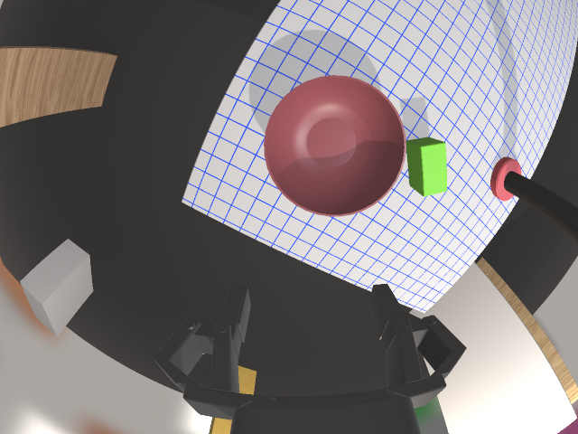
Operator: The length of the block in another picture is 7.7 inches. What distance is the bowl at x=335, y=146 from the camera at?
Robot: The scene depth at the bowl at x=335, y=146 is 13 inches.
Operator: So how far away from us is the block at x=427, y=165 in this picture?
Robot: The distance between the lens and the block at x=427, y=165 is 11.3 inches.
